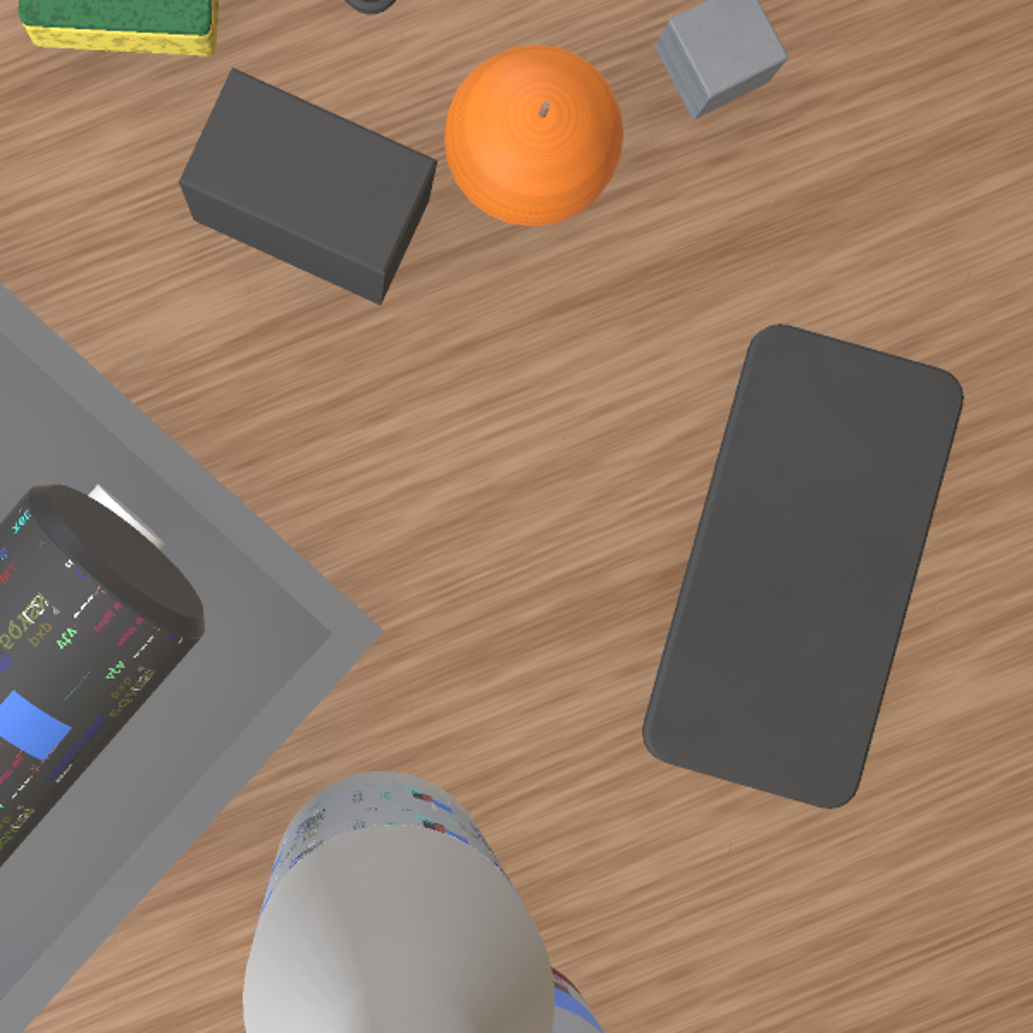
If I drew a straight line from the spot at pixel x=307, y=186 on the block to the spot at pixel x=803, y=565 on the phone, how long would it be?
215 millimetres
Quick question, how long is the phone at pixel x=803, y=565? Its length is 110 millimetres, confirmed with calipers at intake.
110 millimetres
